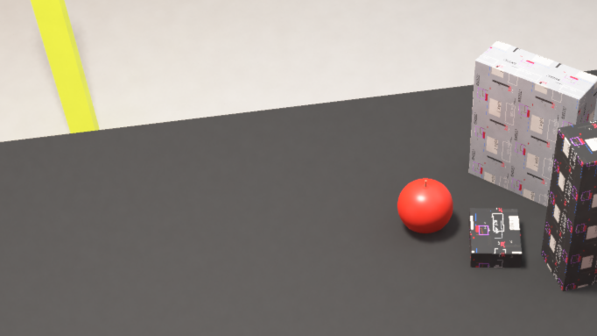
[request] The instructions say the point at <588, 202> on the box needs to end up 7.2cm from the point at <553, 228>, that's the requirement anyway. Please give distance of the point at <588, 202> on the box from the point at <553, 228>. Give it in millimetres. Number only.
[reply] 93
